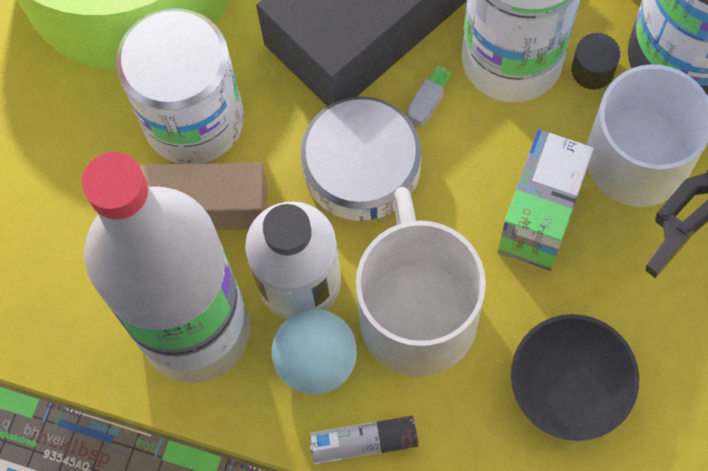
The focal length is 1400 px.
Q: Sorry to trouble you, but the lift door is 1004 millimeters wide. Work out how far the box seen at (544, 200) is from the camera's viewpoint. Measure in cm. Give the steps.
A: Real size: about 3.9 cm
Opposite edges: (516, 190), (572, 209)
Size in pixels = sqrt((572 - 516)^2 + (209 - 190)^2) = 59 px
Depth = focal length * real size / size in pixels = 1400 * 3.9 / 59 = 92.5 cm
